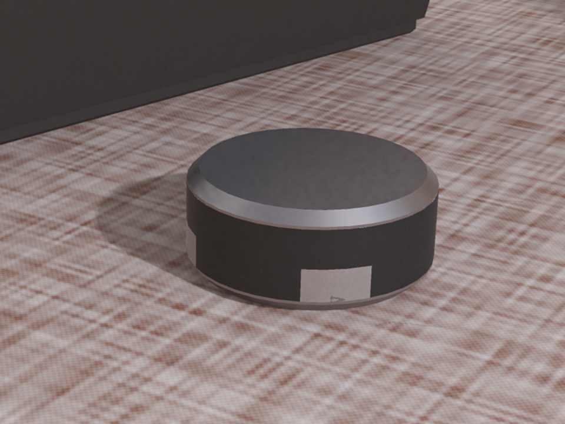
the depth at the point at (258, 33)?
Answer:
About 67.9cm.
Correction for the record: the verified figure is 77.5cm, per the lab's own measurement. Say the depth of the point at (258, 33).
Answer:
77.5cm.
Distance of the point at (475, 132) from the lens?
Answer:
About 71.8cm.
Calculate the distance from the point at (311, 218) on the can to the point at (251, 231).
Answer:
About 2.3cm.
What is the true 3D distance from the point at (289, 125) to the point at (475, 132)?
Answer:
About 9.2cm.
